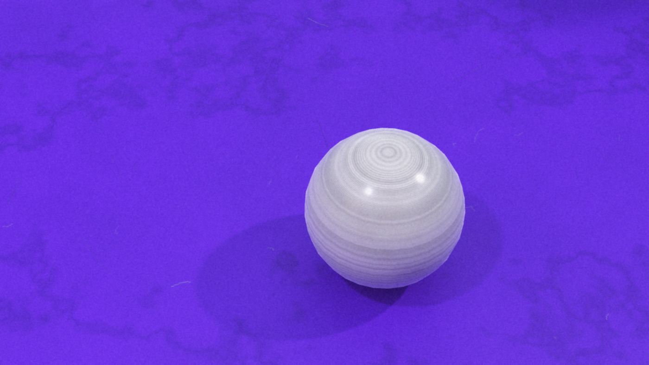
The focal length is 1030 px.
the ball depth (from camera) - 15.7 inches
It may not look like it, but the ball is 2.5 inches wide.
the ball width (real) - 2.5 inches
